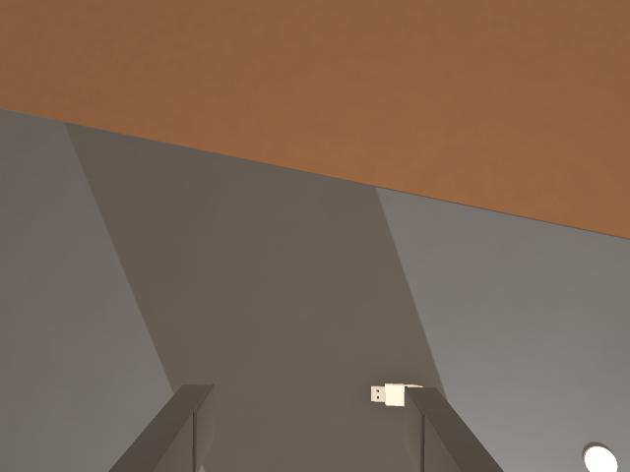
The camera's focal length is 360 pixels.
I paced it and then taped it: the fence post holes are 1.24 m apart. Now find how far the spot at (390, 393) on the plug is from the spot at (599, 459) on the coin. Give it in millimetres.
159 mm or so.
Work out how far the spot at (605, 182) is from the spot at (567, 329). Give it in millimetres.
1063 mm
